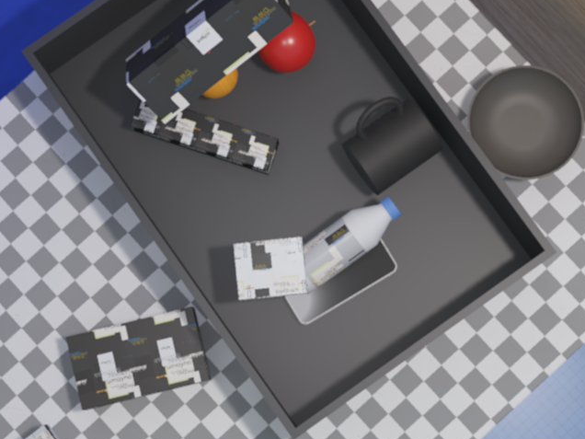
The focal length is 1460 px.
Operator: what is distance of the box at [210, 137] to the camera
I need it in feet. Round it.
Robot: Maybe 6 feet.
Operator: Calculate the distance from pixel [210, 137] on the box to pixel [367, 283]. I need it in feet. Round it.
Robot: Around 1 foot.
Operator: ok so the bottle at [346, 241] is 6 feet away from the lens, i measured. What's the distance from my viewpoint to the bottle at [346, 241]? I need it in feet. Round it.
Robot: 6 feet, as you mentioned.
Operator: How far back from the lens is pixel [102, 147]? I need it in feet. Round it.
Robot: 6 feet from the camera.
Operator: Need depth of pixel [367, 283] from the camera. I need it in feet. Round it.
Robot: It's 6 feet away.
